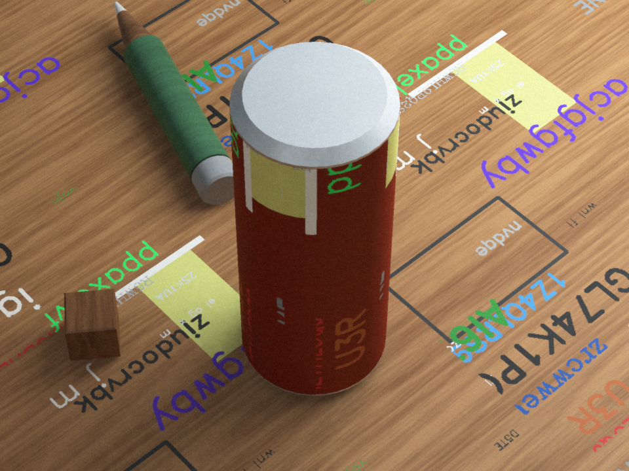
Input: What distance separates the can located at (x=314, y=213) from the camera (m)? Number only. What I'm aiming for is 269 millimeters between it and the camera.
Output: 0.527
